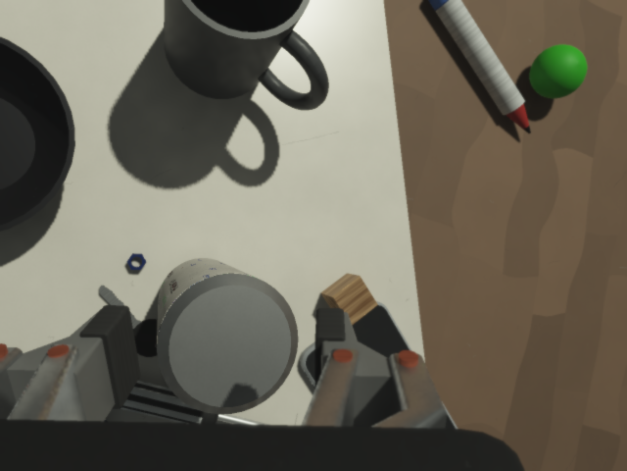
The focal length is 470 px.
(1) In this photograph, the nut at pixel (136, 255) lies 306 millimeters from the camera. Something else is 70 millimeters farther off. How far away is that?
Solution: 376 millimeters
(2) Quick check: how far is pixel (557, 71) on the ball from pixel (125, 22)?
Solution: around 327 millimeters
